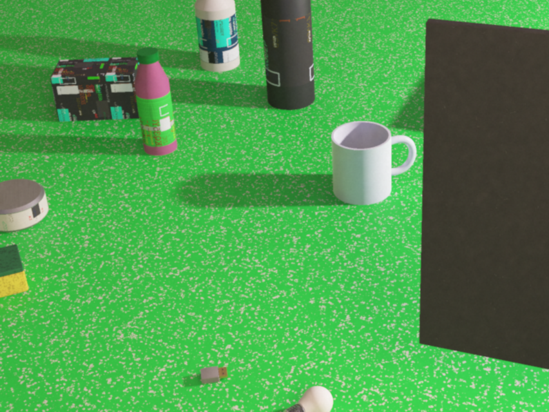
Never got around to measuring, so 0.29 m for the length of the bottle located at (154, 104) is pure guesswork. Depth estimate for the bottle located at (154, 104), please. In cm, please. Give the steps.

Real size ≈ 16.0 cm
Opposite edges: (146, 47), (161, 155)
Size in pixels = √((161 - 146)² + (155 - 47)²) = 109 px
Focal length ≈ 1010 px
Distance = focal length × real size / size in pixels = 1010 × 16.0 / 109 = 148.3 cm
